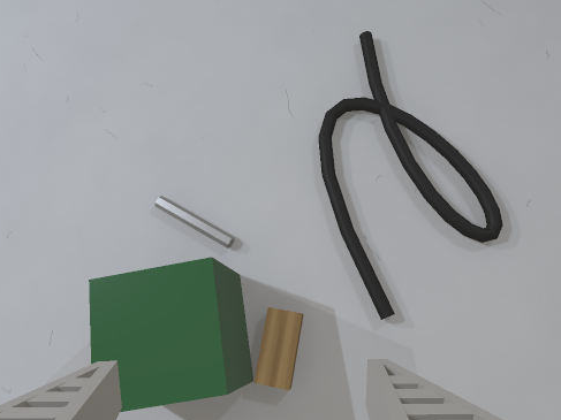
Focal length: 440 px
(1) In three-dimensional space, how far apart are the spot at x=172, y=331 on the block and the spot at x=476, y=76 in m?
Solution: Around 0.197 m.
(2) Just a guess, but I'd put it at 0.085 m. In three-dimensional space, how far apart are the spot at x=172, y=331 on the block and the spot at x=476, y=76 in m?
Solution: About 0.197 m apart.
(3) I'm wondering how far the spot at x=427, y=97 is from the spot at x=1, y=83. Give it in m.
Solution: The distance is about 0.251 m.
